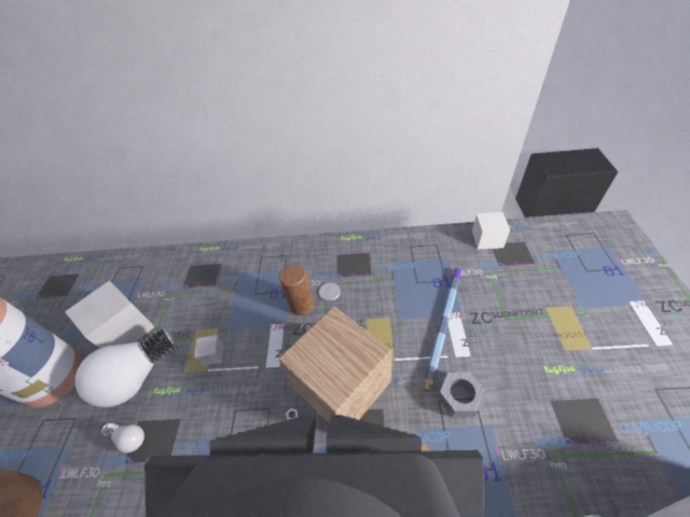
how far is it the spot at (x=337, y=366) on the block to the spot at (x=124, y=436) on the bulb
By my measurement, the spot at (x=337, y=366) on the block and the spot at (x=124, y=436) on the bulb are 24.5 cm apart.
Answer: Taking depth into account, the spot at (x=337, y=366) on the block and the spot at (x=124, y=436) on the bulb are 24.5 cm apart.
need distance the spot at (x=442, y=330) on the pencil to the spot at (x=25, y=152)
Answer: From the spot at (x=442, y=330) on the pencil to the spot at (x=25, y=152) it is 111.9 cm.
